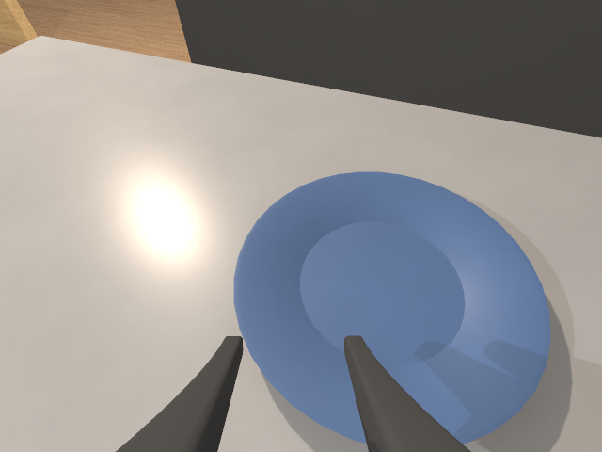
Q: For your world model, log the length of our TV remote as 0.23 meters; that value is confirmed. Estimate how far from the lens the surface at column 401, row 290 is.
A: 0.195 meters.
